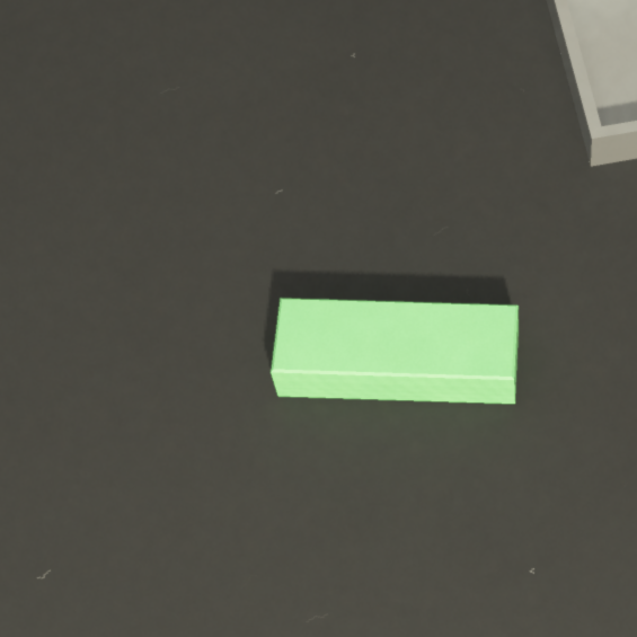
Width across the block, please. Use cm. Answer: 3.3
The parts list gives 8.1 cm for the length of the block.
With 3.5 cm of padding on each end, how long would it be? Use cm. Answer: 15.1
